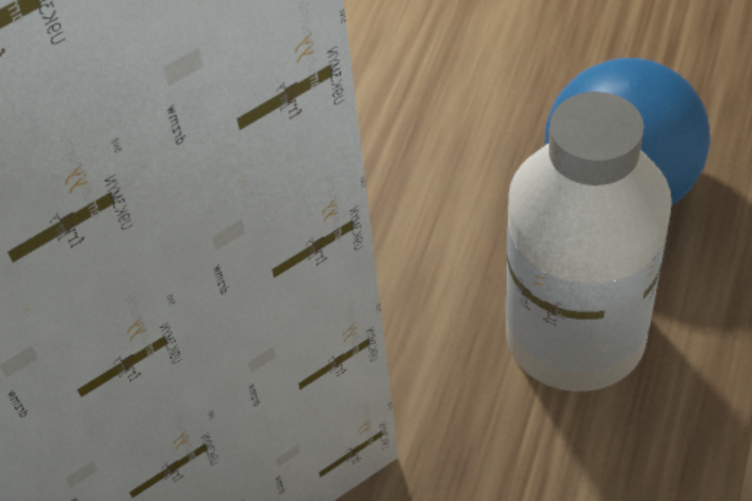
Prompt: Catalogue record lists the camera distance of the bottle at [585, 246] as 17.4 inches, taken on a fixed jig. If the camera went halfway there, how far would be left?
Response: 8.7 inches

